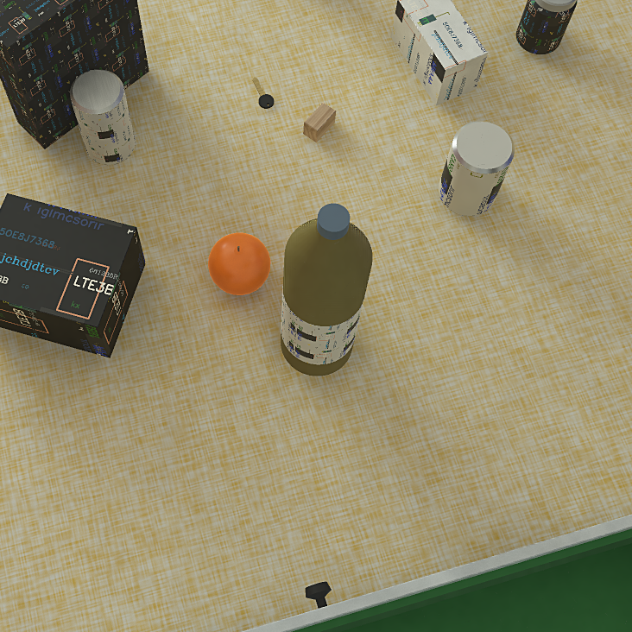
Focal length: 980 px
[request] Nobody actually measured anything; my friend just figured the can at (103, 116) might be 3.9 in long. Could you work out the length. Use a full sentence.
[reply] The overall length of the can at (103, 116) works out to 5 in.
